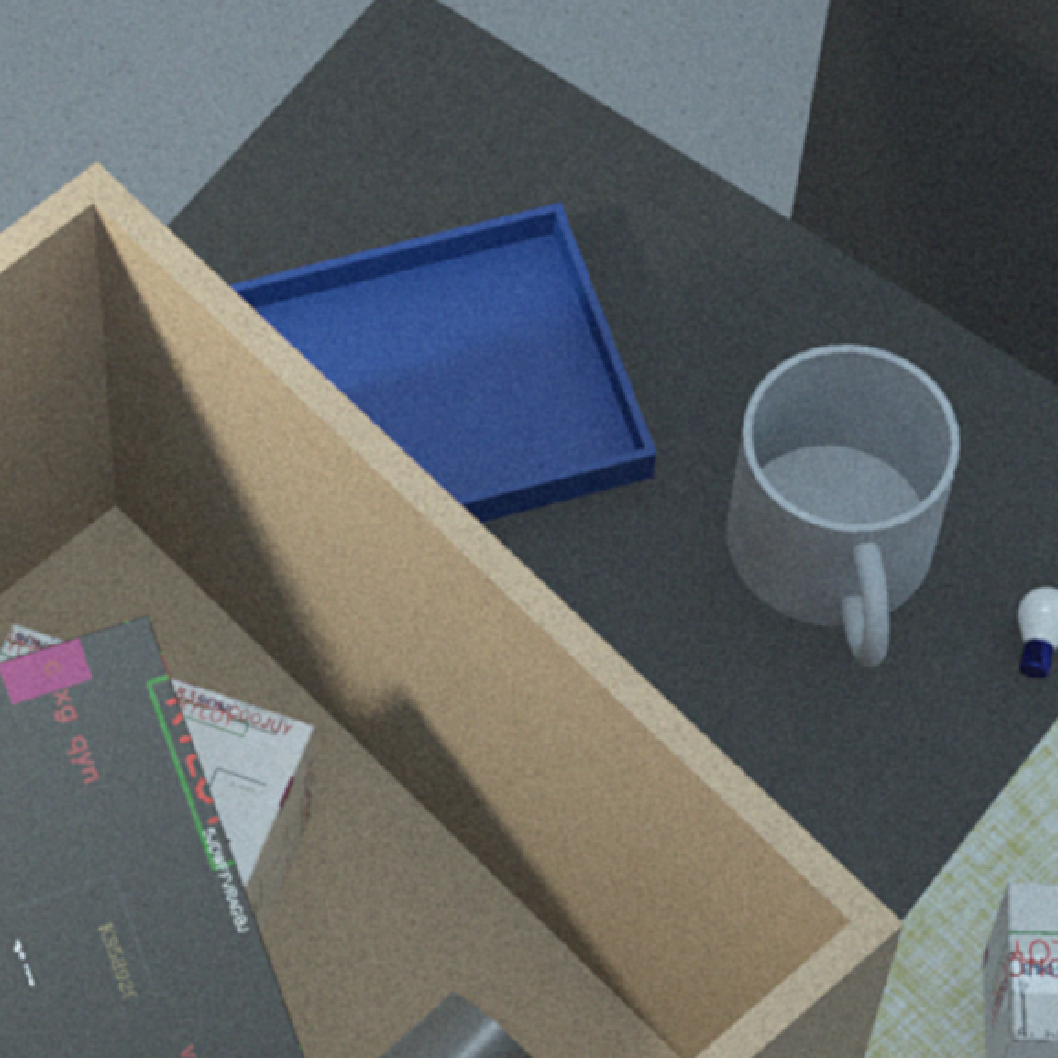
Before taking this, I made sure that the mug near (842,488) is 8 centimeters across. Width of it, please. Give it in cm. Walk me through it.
Real size = 8.0 cm (given)
Answer: 8.0 cm
